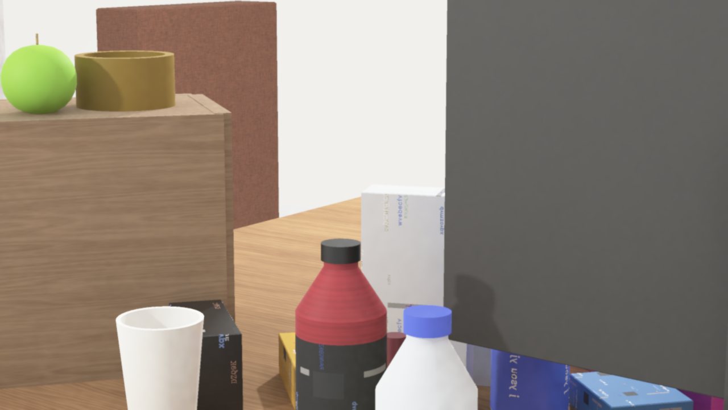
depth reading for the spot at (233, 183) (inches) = 139
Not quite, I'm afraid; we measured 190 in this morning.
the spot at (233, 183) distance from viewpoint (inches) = 190
